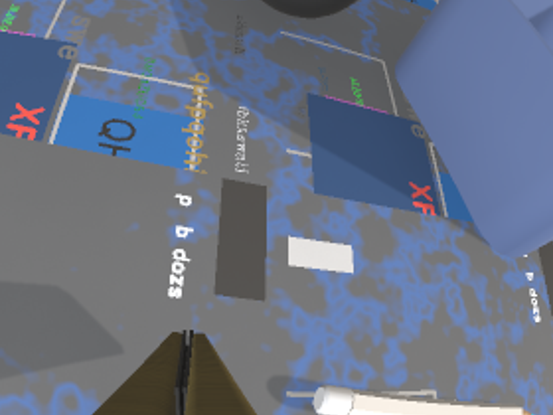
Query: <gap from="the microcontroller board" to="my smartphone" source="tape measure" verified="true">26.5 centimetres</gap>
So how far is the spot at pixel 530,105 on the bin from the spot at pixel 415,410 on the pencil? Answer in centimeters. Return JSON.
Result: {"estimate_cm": 11.3}
